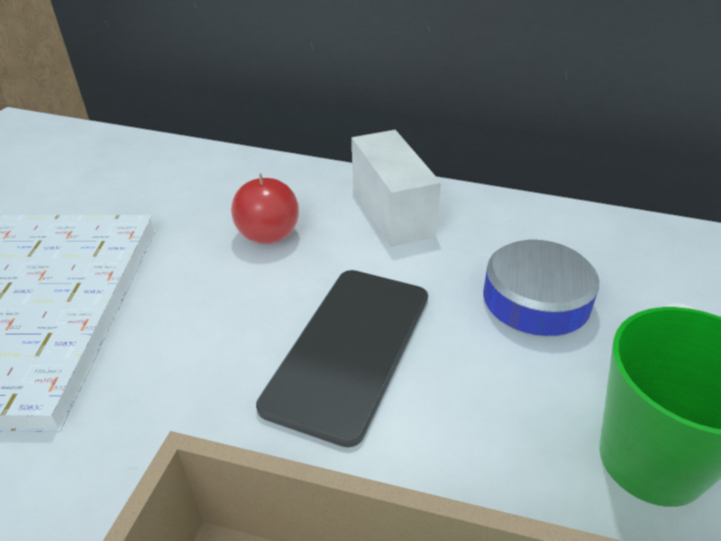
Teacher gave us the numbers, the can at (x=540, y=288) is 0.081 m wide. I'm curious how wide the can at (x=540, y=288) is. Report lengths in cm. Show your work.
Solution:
Real span ~ 8.1 cm (as stated)
So the width is 8.1 cm.
